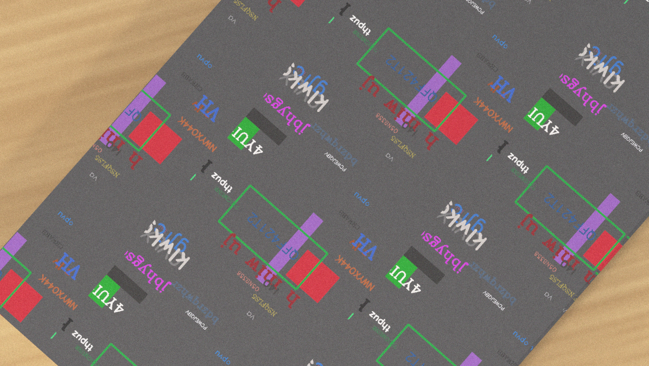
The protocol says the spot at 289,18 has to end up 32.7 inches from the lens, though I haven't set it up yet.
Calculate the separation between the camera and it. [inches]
approx. 29.5 inches

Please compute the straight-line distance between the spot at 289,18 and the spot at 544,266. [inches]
approx. 4.2 inches

